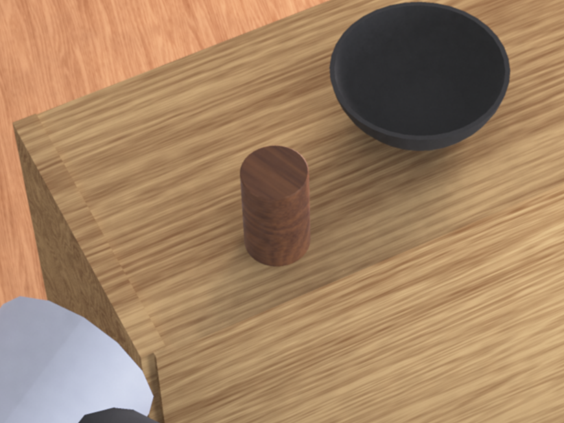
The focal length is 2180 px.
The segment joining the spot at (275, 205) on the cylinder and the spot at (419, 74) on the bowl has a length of 0.6 ft.
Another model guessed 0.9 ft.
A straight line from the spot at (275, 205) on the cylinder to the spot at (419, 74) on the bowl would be 0.6 ft long.
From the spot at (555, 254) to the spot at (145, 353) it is 0.9 ft.
